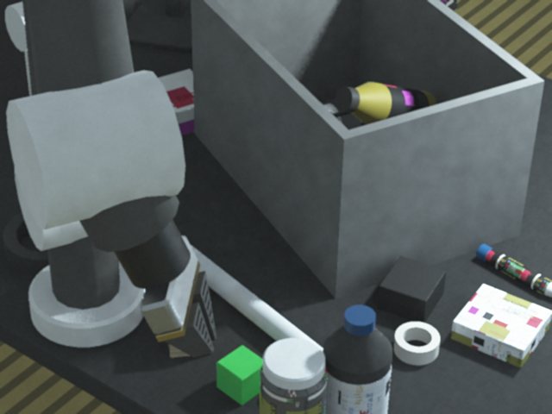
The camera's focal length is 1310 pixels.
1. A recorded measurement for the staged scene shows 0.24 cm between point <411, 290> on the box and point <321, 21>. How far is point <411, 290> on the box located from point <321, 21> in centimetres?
It looks closer to 45.6 cm, so I'd double-check that 0.24 cm.
